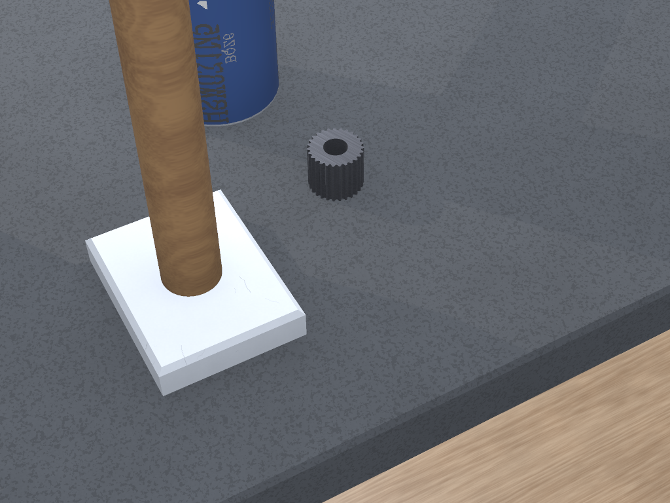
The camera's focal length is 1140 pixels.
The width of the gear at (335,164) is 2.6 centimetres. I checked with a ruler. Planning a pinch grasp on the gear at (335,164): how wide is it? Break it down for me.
Physical span: about 2.6 cm (given)
Answer: 2.6 cm
